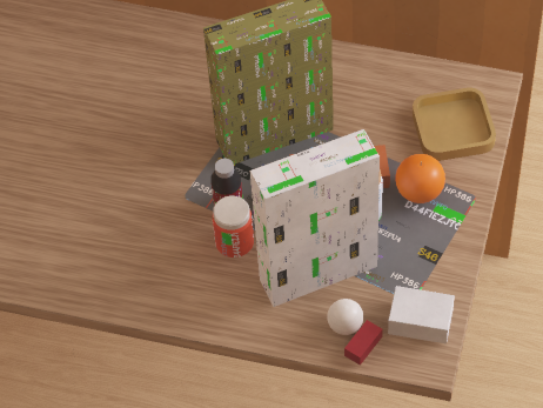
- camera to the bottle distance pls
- It's about 8.8 feet away.
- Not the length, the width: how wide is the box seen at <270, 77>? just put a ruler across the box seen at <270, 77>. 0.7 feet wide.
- Using the given value, 0.7 feet.
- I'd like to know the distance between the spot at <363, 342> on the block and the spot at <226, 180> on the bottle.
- It comes to 1.2 feet.
